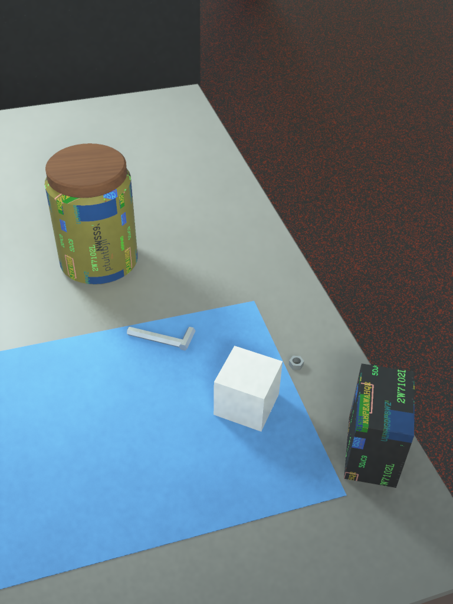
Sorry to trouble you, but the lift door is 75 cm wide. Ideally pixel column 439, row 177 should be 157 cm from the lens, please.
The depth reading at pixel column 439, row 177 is 210 cm.
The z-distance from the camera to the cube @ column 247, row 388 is 62 cm.
